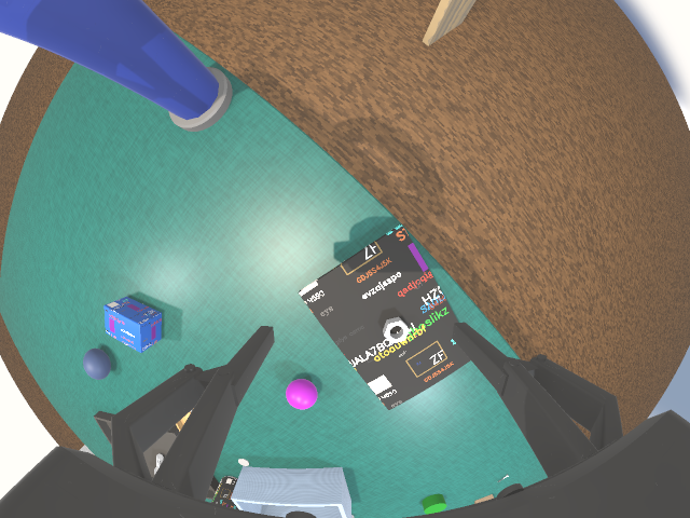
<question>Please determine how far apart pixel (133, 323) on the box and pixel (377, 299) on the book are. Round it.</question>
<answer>Straight line: 0.32 m.</answer>
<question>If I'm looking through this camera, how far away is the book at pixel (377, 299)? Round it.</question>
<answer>Roughly 0.3 m from the viewpoint.</answer>
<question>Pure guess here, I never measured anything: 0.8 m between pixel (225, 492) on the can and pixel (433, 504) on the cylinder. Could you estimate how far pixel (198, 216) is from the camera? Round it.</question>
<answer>Its depth is about 0.3 m.</answer>
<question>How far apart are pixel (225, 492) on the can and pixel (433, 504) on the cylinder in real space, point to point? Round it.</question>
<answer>Looks like 0.39 m.</answer>
